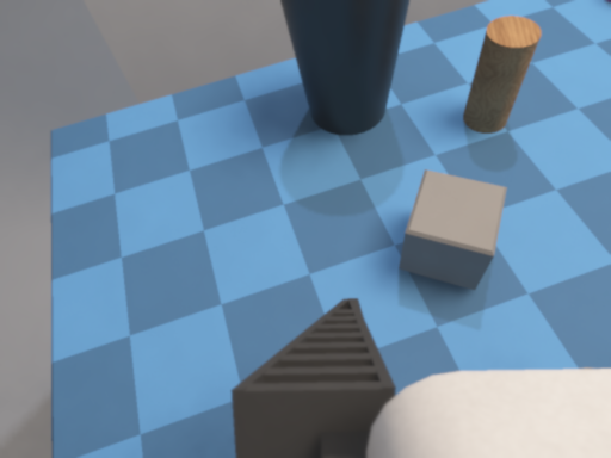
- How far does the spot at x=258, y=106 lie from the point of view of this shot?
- 27.8 centimetres
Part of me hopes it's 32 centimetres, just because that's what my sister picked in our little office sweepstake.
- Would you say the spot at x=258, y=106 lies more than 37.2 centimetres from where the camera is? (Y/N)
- N
